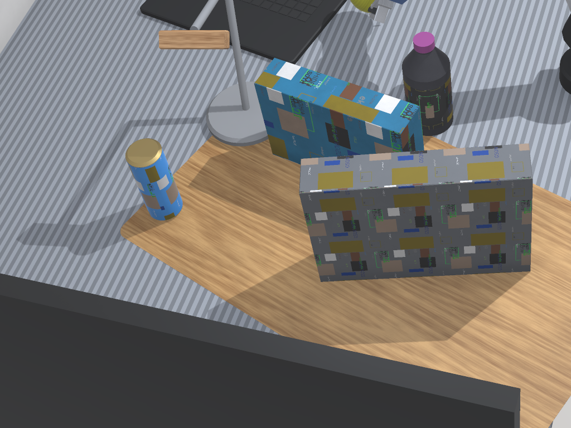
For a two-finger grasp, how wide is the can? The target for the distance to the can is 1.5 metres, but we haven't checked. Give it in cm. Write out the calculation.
Depth ≈ 158.2 cm
Edges: (138, 185), (171, 173)
Size in the image = √((171 − 138)² + (185 − 173)²) = 35 px
Focal length ≈ 1110 px
True size = depth × size in the image ÷ focal length = 158.2 × 35 ÷ 1110 = 5.0 cm
